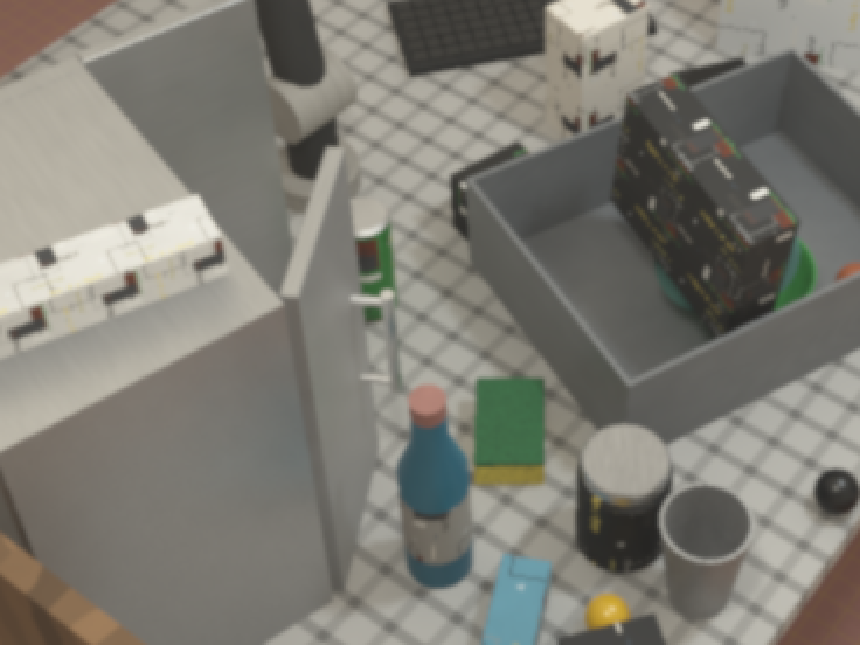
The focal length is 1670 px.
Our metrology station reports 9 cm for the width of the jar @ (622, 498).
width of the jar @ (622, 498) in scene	9 cm
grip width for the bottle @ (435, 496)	7 cm
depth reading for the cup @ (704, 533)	169 cm
